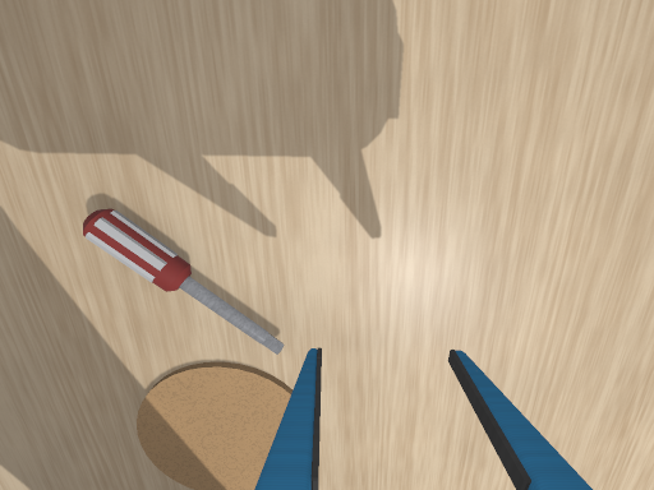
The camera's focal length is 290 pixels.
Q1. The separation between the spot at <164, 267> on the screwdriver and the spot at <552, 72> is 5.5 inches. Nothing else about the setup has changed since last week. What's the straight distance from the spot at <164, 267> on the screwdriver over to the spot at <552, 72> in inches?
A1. 5.5 inches.

